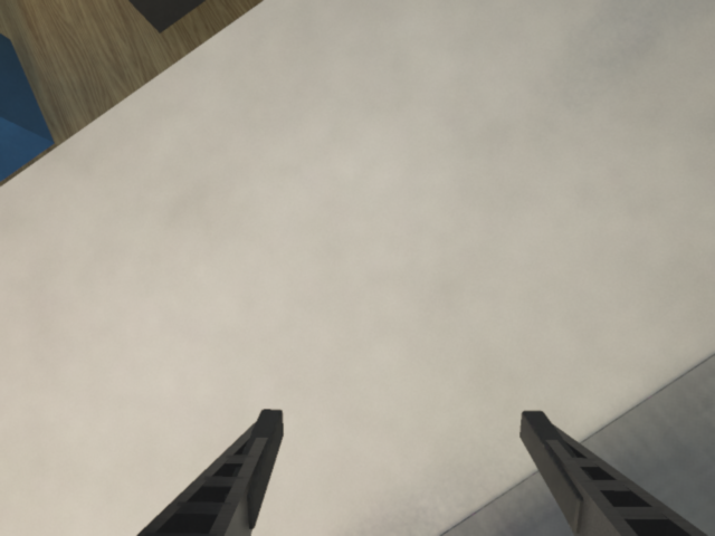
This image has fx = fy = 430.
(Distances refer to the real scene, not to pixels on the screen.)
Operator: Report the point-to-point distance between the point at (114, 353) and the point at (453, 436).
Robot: About 0.173 meters
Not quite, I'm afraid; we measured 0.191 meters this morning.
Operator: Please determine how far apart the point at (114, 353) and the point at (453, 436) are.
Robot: 0.191 meters
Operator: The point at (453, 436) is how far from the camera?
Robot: About 0.201 meters
